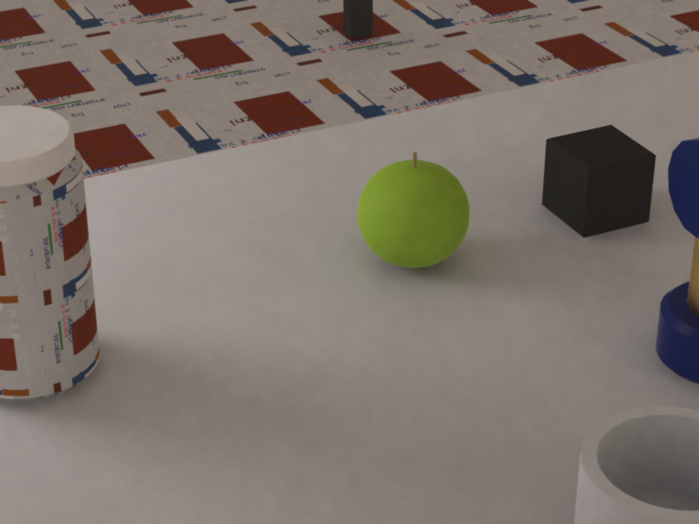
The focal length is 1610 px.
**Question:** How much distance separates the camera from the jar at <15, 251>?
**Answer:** Roughly 84.8cm.

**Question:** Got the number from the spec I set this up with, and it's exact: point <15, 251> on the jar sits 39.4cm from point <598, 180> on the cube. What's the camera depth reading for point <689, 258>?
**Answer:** That's 104.2cm.

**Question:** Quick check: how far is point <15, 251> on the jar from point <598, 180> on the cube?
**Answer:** 39.4cm

